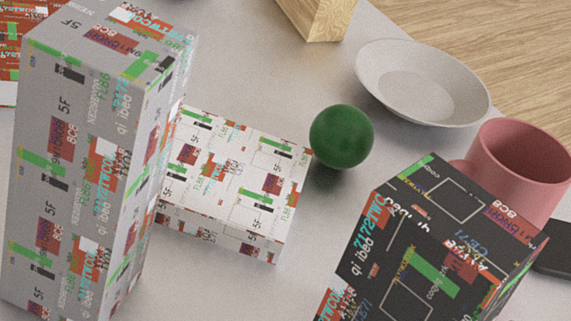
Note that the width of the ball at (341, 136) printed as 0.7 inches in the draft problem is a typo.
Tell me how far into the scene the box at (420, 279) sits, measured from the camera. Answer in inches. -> 19.3 inches
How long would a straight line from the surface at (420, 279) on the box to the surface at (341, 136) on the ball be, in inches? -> 9.6 inches
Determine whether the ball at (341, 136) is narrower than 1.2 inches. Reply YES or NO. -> NO
